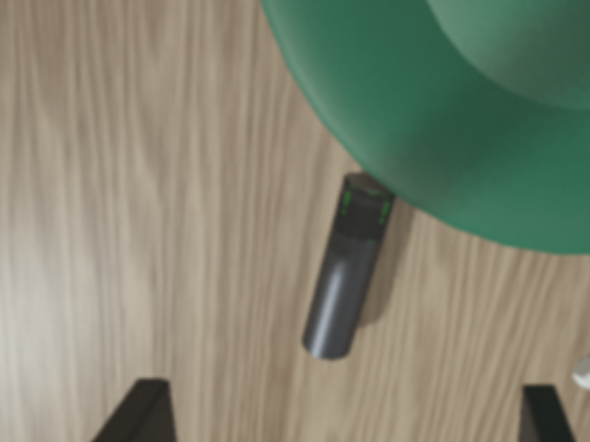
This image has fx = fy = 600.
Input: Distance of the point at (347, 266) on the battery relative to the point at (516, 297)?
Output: Approximately 0.051 meters.
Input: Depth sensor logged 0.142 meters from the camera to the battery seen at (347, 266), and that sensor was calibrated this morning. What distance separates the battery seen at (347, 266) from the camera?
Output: 0.142 meters.
